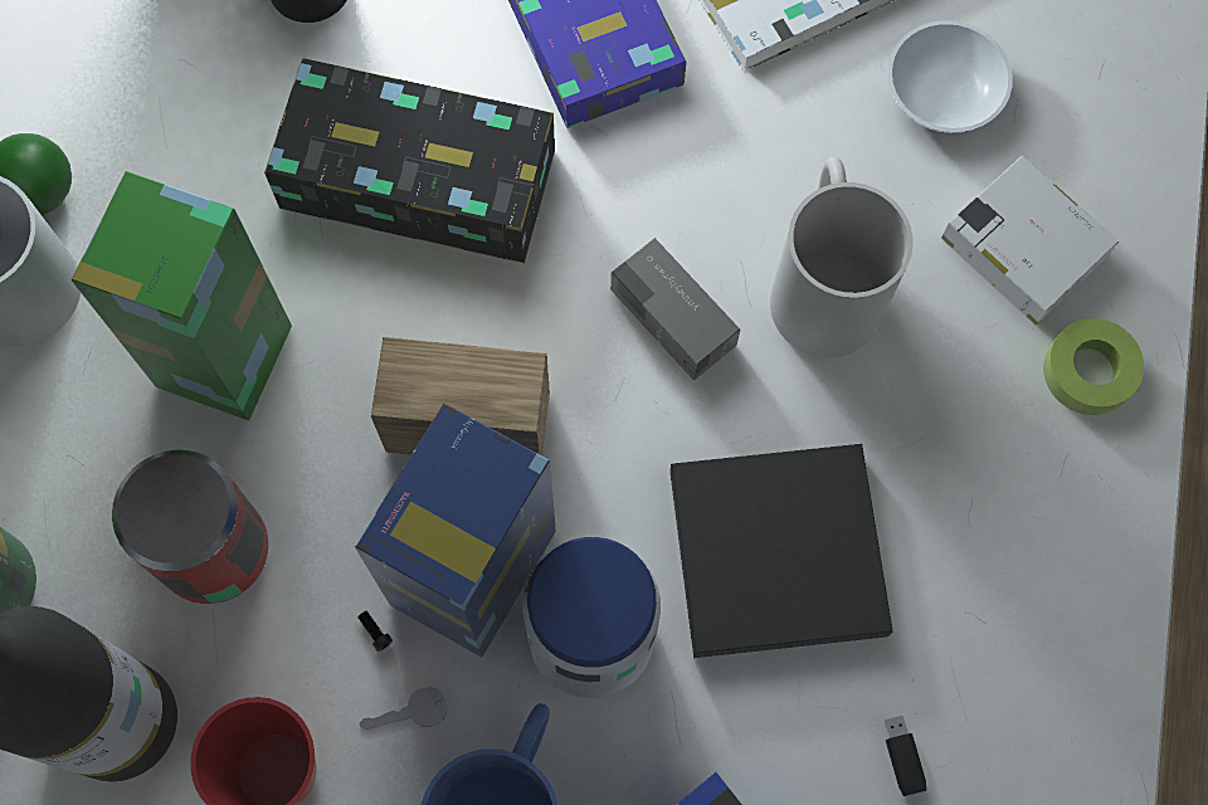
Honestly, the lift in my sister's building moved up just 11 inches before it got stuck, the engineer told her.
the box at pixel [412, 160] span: 7.2 inches.
